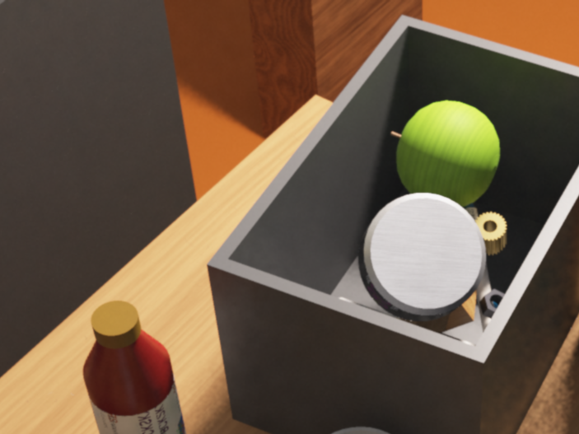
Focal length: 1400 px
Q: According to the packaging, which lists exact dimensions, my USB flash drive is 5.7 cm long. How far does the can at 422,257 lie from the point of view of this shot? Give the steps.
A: Physical size ≈ 8.8 cm
Opposite edges: (376, 302), (466, 212)
Apparent size = √((466 − 376)² + (302 − 212)²) = 127 px
Depth = focal length × physical size ÷ apparent size = 1400 × 8.8 ÷ 127 = 97.0 cm
